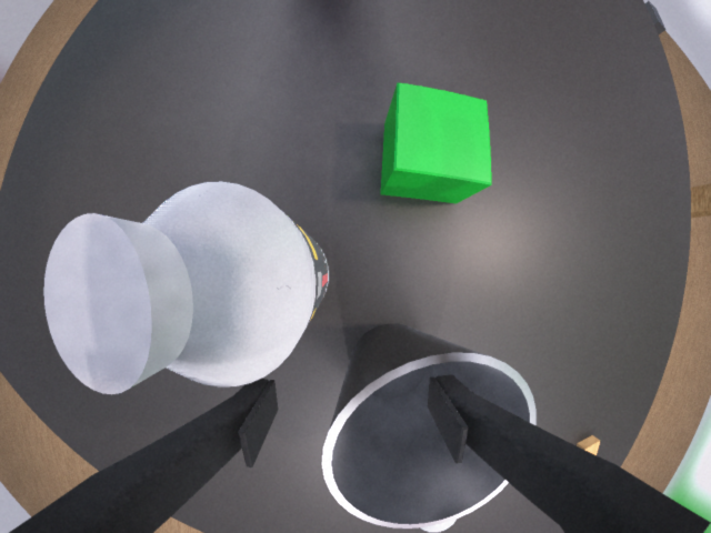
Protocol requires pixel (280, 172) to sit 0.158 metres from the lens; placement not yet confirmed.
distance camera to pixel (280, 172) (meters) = 0.194
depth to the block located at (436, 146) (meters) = 0.142
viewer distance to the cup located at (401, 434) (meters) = 0.152
